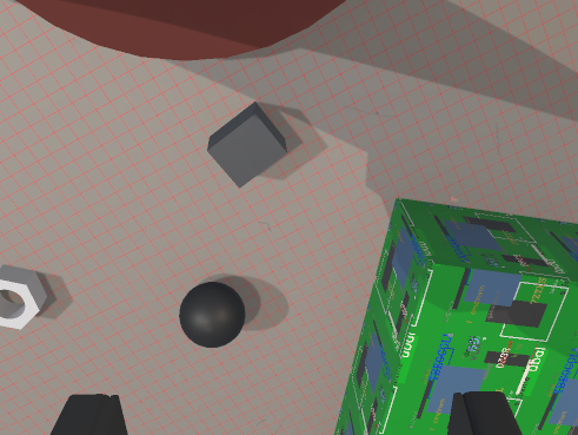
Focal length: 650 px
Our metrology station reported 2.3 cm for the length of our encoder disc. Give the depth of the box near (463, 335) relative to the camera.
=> The camera is 32.9 cm from the box near (463, 335).
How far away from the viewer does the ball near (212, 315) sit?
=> The depth is 37.2 cm.
